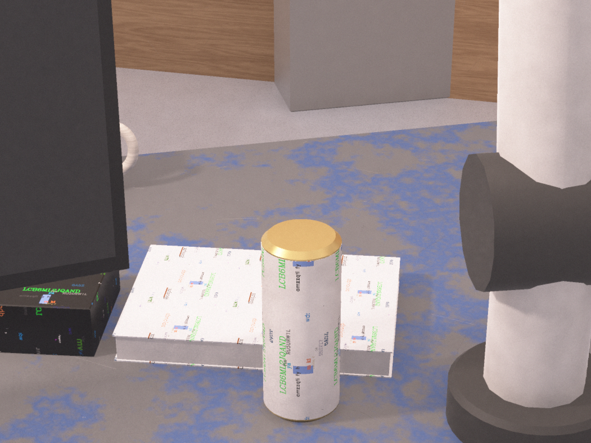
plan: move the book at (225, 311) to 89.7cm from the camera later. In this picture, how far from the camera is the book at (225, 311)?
Close to 100.8cm.

